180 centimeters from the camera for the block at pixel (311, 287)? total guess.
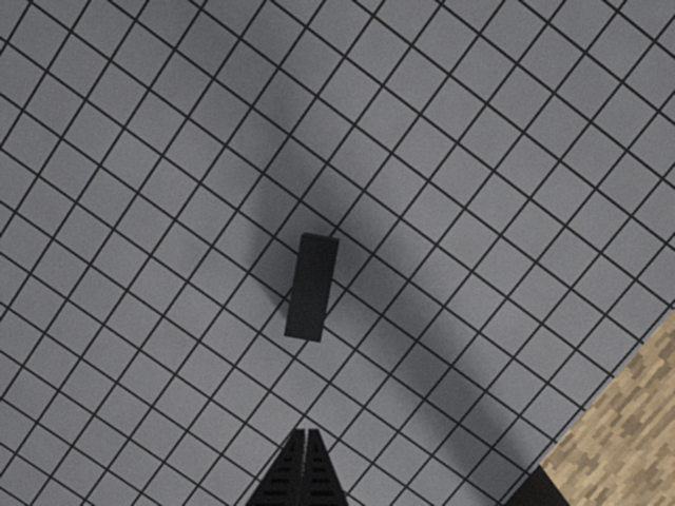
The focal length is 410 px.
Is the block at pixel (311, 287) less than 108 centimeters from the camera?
Yes.

